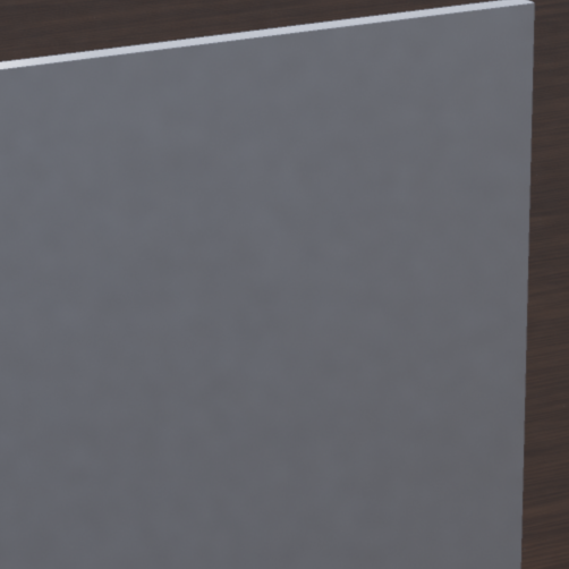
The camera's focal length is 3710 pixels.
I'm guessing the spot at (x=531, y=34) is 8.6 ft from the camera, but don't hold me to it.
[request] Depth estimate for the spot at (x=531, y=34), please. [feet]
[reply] 9.9 ft
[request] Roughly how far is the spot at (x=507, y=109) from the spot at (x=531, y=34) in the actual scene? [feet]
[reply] 0.2 ft
